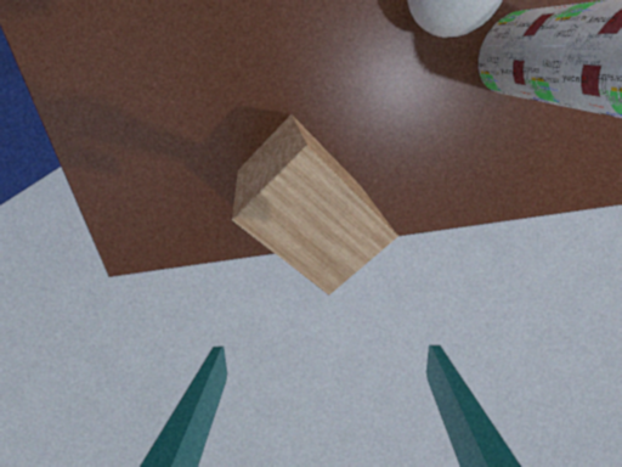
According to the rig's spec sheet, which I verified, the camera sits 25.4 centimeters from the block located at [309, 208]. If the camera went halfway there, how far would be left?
That would be 12.7 centimeters.
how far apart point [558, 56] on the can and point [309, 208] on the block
I get 19.7 centimeters.
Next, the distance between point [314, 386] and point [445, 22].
207.5 centimeters
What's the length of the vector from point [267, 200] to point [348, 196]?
I get 5.7 centimeters.
